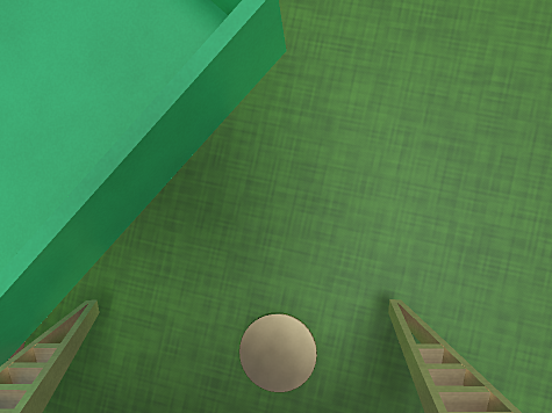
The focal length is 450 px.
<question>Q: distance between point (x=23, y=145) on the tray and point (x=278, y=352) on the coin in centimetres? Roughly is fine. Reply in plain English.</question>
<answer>It's about 10 centimetres.</answer>
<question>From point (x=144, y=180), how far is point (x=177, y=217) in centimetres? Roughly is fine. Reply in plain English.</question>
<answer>Somewhere around 2 centimetres.</answer>
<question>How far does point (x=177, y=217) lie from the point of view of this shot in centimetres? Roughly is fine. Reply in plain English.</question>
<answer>Roughly 14 centimetres from the viewpoint.</answer>
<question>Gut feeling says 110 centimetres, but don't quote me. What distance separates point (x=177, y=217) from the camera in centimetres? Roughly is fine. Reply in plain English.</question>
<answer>Estimated at 14 centimetres.</answer>
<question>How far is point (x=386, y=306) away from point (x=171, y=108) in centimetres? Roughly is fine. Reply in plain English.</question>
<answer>Close to 8 centimetres.</answer>
